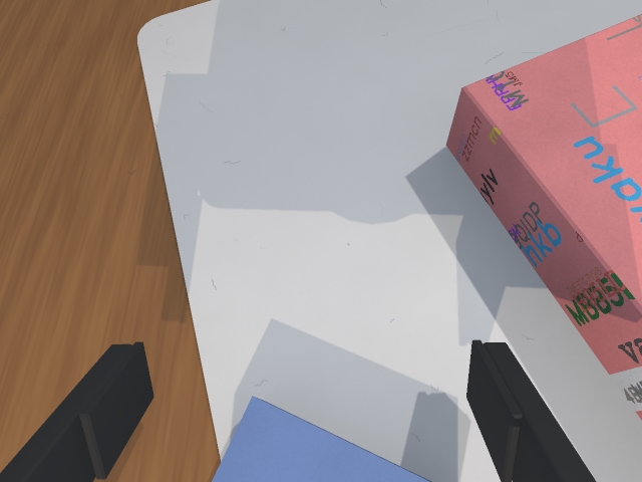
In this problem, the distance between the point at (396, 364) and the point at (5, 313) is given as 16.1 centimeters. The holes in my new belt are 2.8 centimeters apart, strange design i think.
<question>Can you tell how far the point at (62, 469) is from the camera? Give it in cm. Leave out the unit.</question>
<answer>9.9</answer>
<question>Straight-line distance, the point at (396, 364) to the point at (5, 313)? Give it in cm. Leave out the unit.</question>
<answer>16.1</answer>
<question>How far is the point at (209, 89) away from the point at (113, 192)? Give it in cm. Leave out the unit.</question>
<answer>7</answer>
